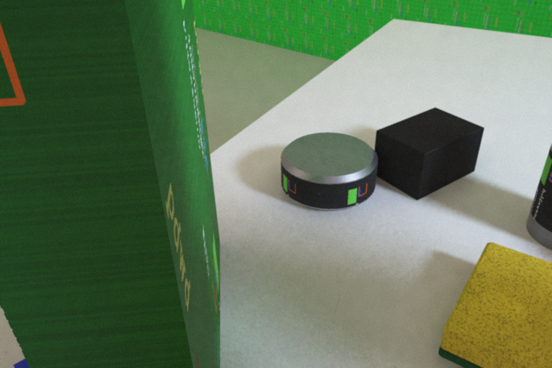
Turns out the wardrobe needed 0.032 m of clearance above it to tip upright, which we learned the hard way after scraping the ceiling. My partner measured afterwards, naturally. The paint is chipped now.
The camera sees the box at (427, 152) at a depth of 0.406 m.
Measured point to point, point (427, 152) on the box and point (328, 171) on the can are 0.083 m apart.
